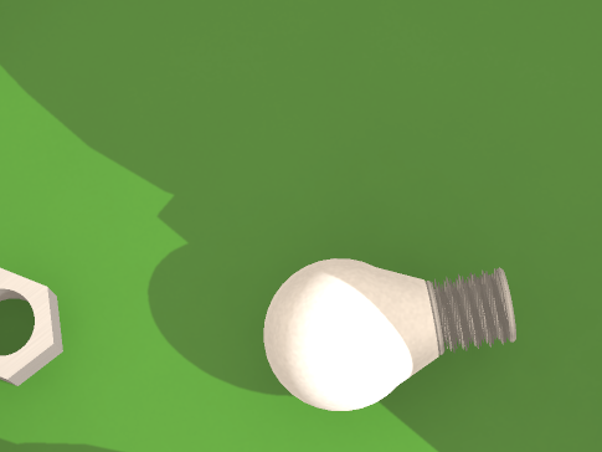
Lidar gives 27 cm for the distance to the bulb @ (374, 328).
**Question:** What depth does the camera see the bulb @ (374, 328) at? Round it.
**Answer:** 27 cm

